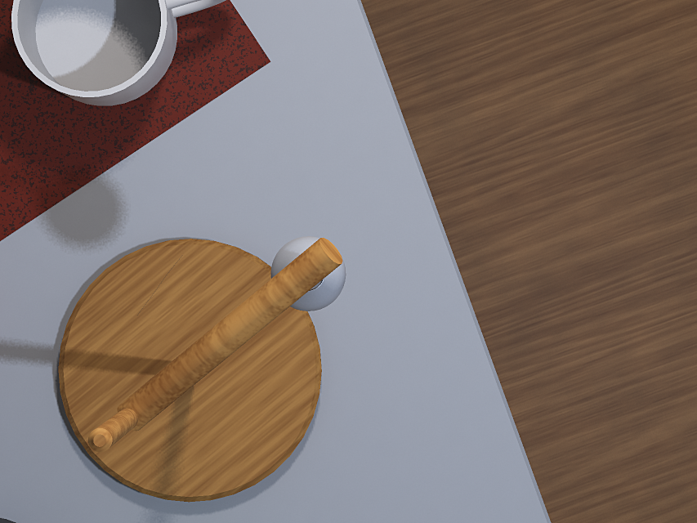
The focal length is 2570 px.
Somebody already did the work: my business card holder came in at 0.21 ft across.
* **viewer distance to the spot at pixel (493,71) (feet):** 6.6
